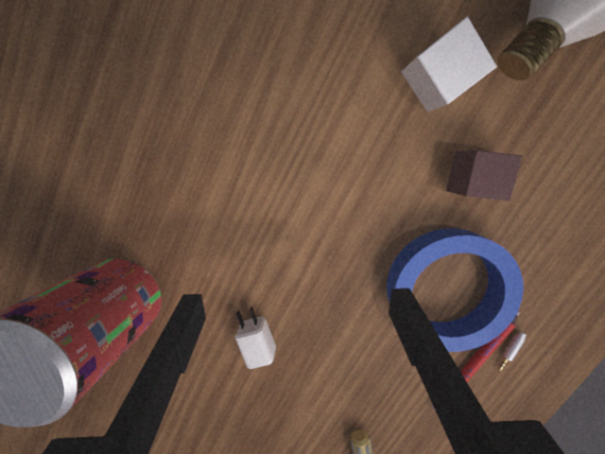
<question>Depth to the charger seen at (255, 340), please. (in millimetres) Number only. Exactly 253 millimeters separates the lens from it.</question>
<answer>253</answer>
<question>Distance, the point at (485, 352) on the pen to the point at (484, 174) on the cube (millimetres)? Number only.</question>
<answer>168</answer>
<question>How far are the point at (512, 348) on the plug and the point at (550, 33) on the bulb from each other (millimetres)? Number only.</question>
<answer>250</answer>
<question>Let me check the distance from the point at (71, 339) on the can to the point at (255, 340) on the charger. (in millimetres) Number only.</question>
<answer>129</answer>
